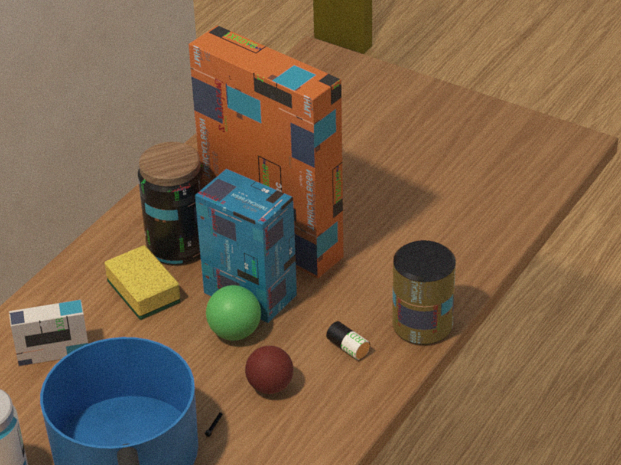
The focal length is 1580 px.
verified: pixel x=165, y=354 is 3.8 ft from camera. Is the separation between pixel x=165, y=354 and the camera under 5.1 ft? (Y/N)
Y
